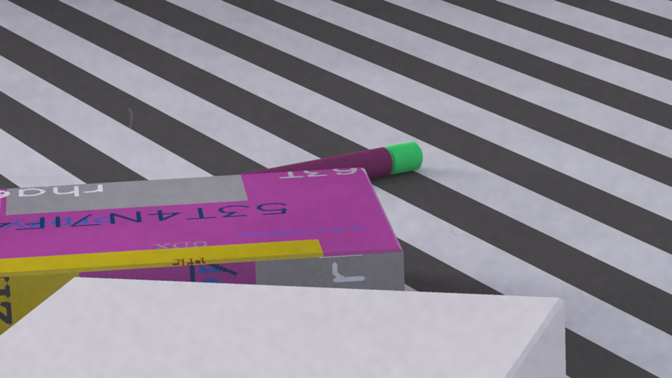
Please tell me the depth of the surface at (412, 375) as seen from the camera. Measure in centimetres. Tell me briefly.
Measured from the camera, the surface at (412, 375) is 50.2 centimeters away.
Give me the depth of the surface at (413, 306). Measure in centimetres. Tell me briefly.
The surface at (413, 306) has a depth from the camera of 54.2 centimeters.
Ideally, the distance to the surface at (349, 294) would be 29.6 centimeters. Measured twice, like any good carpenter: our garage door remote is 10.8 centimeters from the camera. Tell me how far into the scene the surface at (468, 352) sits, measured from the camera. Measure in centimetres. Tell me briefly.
The surface at (468, 352) sits 51.4 centimeters from the camera.
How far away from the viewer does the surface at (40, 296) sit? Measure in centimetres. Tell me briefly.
The surface at (40, 296) has a depth from the camera of 63.4 centimeters.
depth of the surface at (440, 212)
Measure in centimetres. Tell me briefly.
The surface at (440, 212) is at a depth of 77.2 centimeters.
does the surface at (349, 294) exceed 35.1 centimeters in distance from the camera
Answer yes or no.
Yes.
